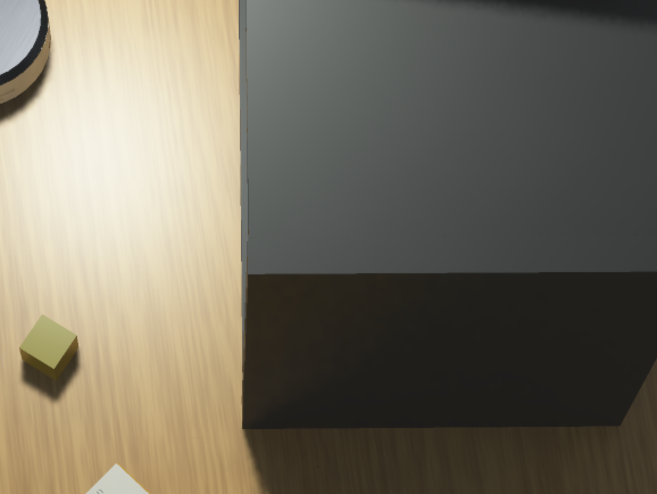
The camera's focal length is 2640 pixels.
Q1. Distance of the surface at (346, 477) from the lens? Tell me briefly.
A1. The range from the camera to the surface at (346, 477) is 1.45 m.

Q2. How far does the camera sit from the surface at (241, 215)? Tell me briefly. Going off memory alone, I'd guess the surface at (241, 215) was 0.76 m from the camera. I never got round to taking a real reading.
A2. Relative to the camera, the surface at (241, 215) sits at a depth of 1.48 m.

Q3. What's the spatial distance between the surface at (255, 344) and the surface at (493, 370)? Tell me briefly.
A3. From the surface at (255, 344) to the surface at (493, 370) it is 0.13 m.

